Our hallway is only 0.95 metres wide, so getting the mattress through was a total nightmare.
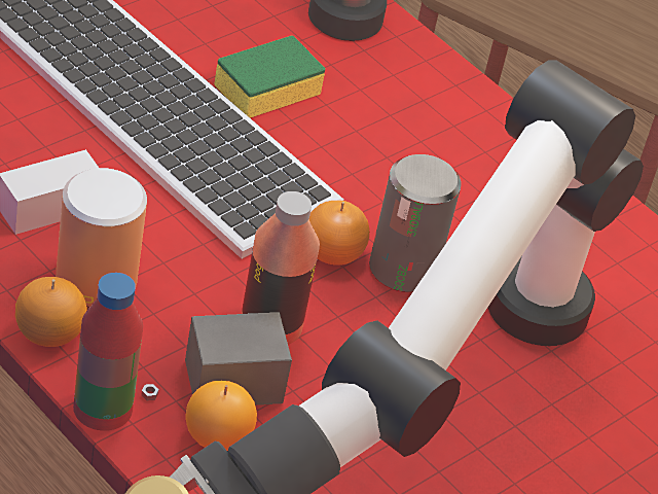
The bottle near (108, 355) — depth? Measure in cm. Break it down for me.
Physical size ≈ 4.9 cm
Edge pixels: (79, 348), (139, 354)
Size in pixels = √((139 - 79)² + (354 - 348)²) = 60 px
Focal length ≈ 2040 px
Distance from the camera = focal length · physical size / size in pixels = 2040 · 4.9 / 60 = 166.6 cm
